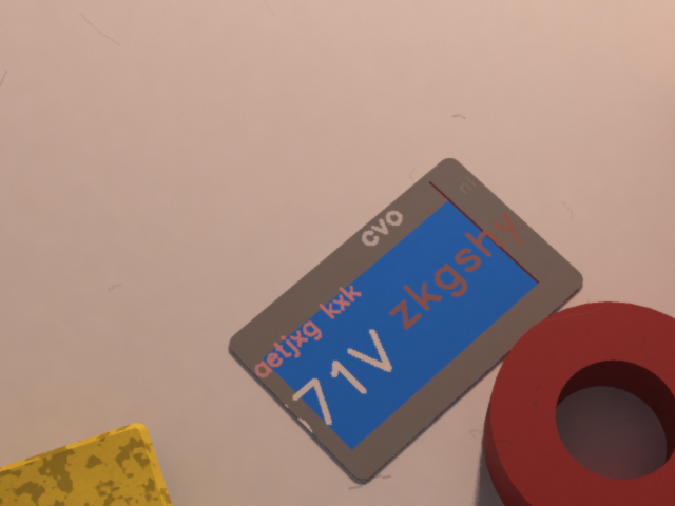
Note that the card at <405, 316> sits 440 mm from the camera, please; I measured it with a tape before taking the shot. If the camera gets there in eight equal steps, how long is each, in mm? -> 55 mm.
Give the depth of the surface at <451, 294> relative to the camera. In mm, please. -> About 443 mm.
